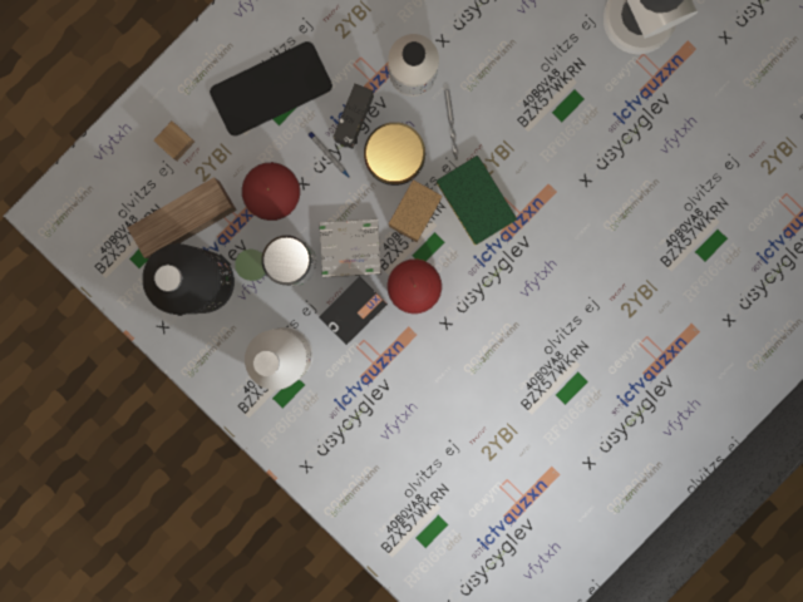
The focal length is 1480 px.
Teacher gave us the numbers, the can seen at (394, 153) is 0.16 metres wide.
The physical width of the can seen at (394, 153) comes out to 0.16 metres.
